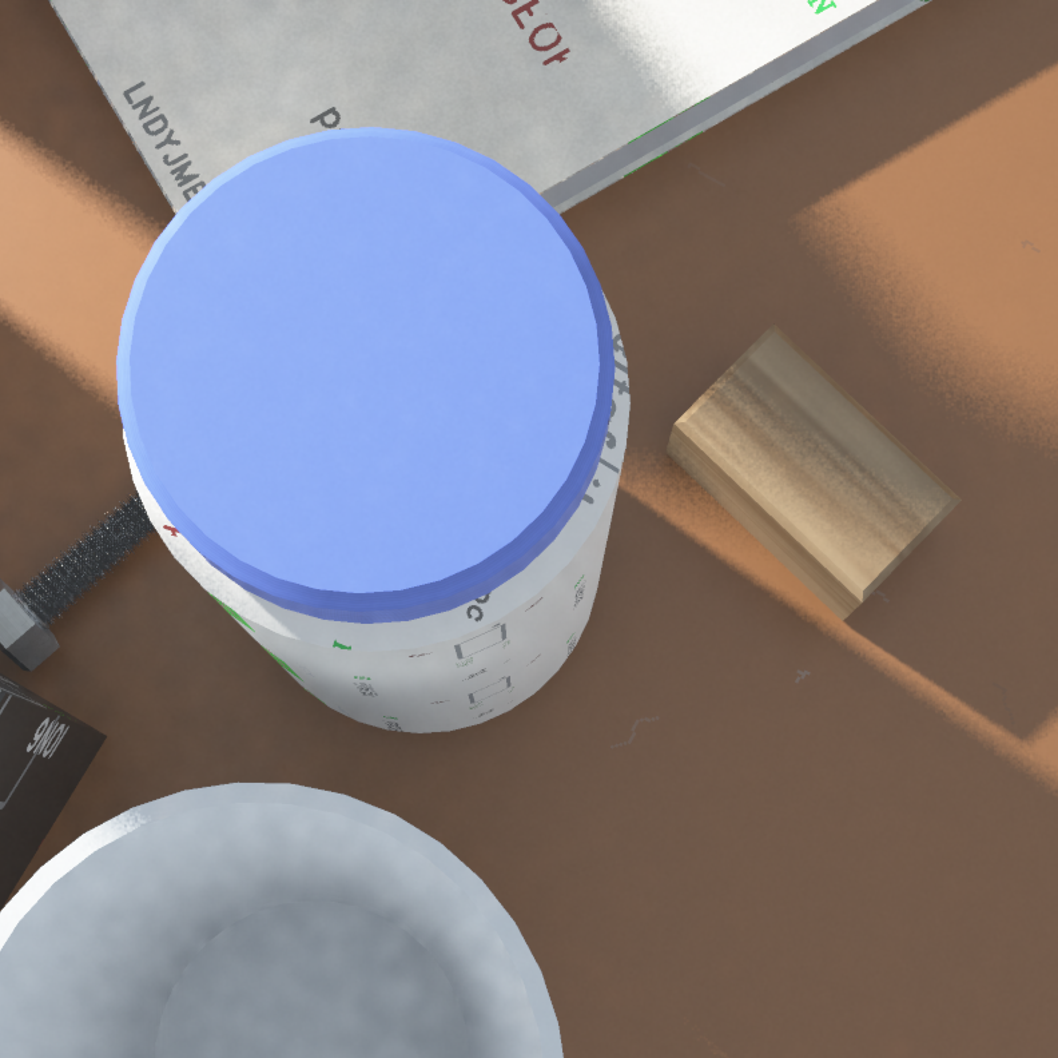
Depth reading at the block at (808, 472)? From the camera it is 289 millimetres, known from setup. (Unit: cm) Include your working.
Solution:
Depth = 28.9 cm (your figure)
So the depth is 28.9 cm.
